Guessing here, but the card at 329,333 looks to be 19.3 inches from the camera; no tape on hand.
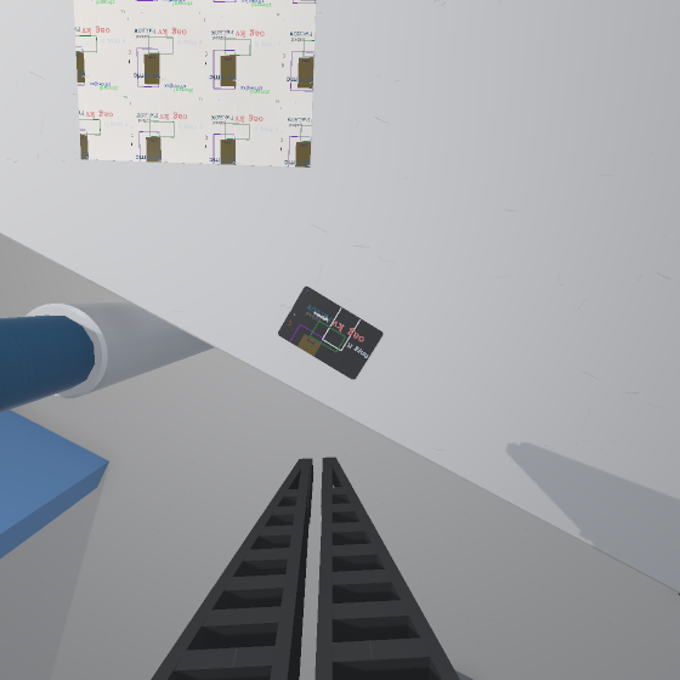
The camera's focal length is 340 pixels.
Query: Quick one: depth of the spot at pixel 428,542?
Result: approximately 51.3 inches
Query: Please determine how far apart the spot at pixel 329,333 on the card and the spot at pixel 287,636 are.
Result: approximately 9.9 inches
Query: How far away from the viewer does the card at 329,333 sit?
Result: approximately 12.5 inches
